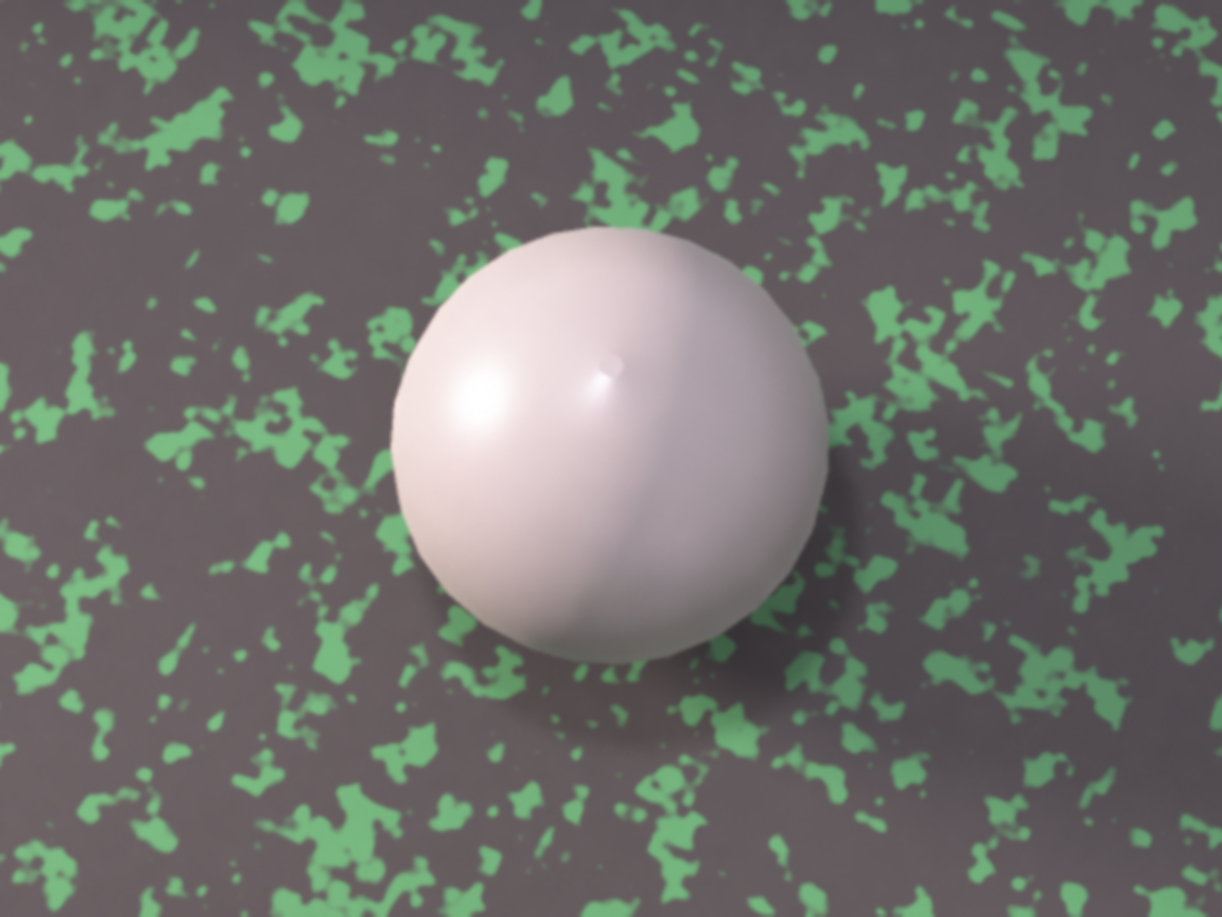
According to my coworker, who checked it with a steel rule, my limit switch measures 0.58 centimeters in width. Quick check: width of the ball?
about 7 centimeters
